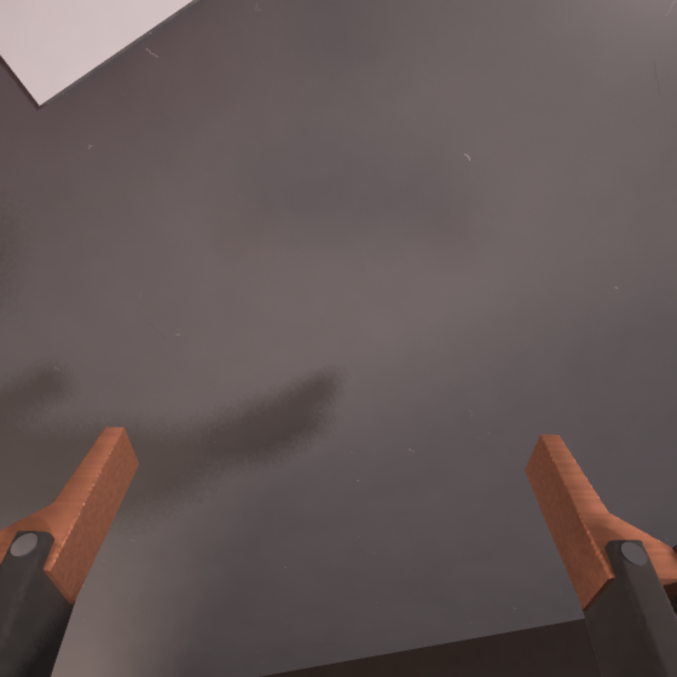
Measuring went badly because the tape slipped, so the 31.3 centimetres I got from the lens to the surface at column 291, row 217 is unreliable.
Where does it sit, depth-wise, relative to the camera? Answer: 15.4 centimetres.
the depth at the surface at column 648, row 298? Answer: 16.9 centimetres.
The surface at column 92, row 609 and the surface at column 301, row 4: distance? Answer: 42 centimetres.
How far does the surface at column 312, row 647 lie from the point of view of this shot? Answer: 37 centimetres.
